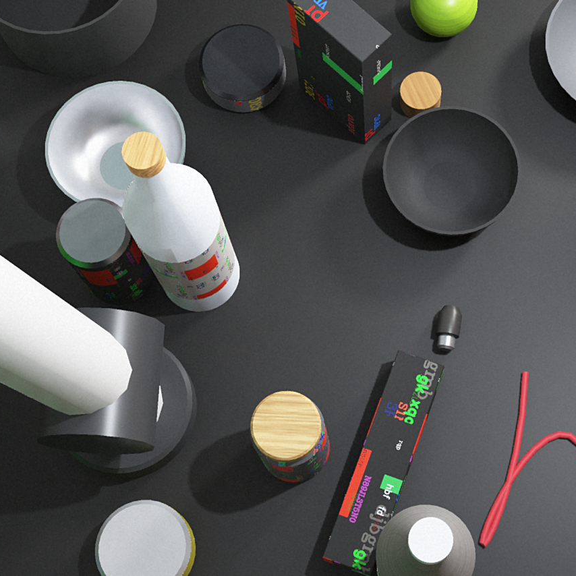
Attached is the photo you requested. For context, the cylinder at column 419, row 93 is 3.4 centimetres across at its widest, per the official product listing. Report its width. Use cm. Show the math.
Actual size ≈ 3.4 cm (your figure)
No estimate is needed, so the answer is 3.4 cm.
